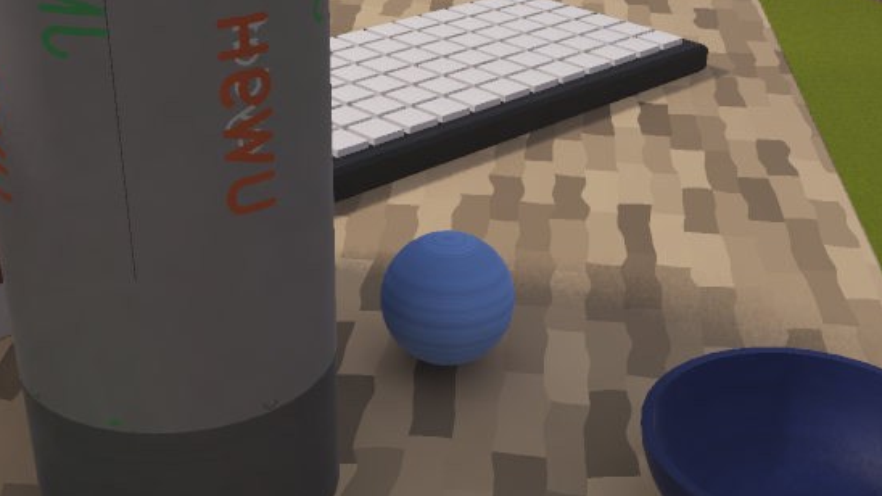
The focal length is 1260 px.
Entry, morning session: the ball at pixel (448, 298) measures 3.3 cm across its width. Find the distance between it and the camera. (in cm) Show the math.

Physical size = 3.3 cm, as given
Edge pixels: (380, 297), (514, 297)
Size in the image = 514 − 380 = 134 px
Distance = focal length × physical size ÷ size in the image = 1260 × 3.3 ÷ 134 = 31.0 cm
